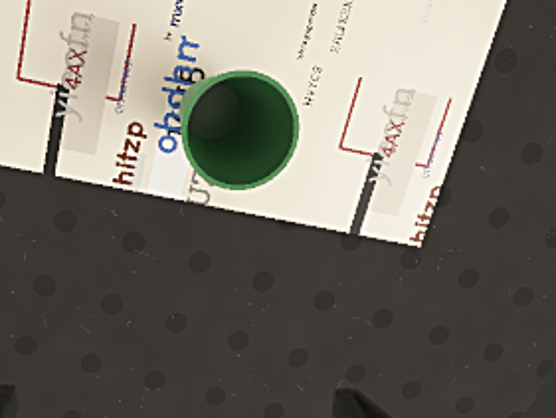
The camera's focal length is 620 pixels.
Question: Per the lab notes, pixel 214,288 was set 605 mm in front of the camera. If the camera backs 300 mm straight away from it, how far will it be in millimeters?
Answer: 905

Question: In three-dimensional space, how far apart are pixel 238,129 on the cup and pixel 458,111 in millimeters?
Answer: 211

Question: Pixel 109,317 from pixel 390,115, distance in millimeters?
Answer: 328

